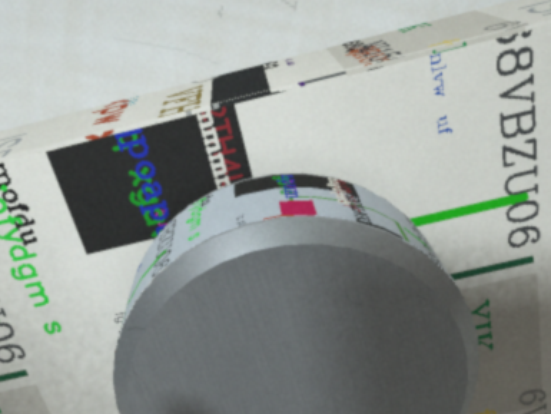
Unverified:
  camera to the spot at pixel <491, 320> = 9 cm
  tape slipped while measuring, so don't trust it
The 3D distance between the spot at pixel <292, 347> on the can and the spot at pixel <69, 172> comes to 7 cm.
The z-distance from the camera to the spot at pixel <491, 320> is 18 cm.
